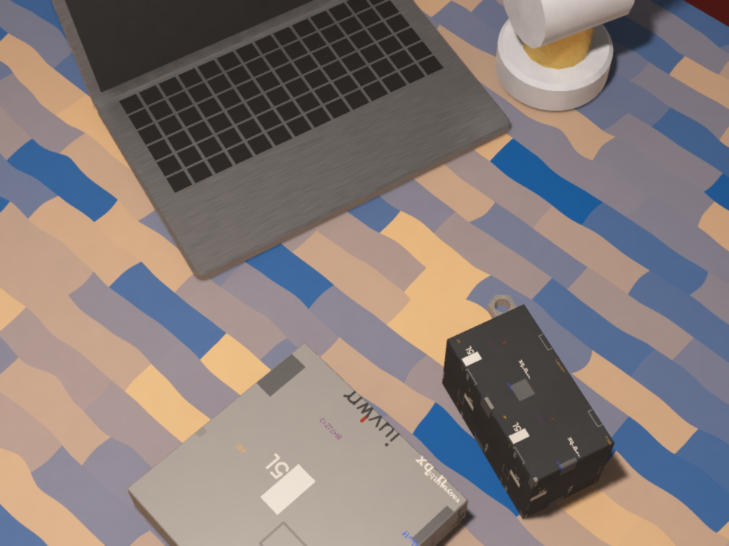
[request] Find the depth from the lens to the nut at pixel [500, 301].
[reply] Looks like 984 mm.
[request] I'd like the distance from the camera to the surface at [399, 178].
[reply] The camera is 1038 mm from the surface at [399, 178].
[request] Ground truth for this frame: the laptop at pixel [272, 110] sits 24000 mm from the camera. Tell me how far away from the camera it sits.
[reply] About 1073 mm, going by the photo. Is 24000 mm a typo?
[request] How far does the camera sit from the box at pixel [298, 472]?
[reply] Looks like 877 mm.
